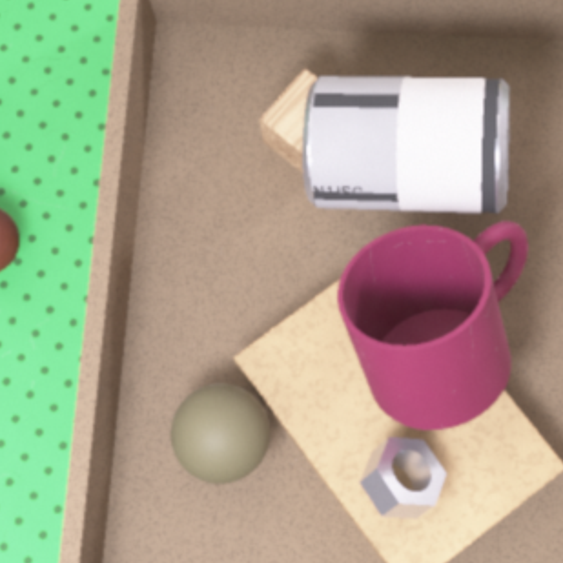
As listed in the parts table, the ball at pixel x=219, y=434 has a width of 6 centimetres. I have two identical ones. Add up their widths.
That comes to 12 centimetres.

